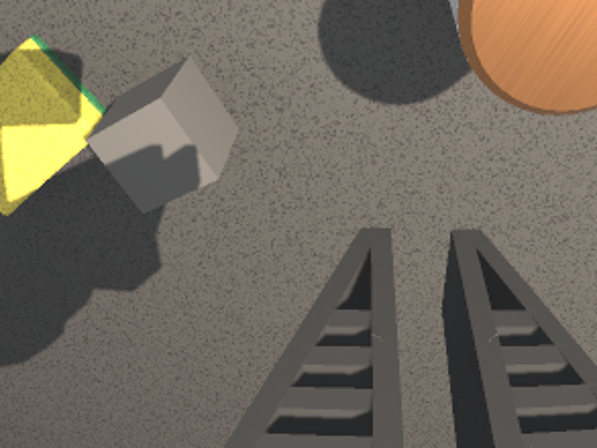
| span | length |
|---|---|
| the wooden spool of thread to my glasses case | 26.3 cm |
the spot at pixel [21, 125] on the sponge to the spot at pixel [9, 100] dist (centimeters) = 1.6
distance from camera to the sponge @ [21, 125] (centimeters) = 33.8
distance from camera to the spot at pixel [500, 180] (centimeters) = 35.1
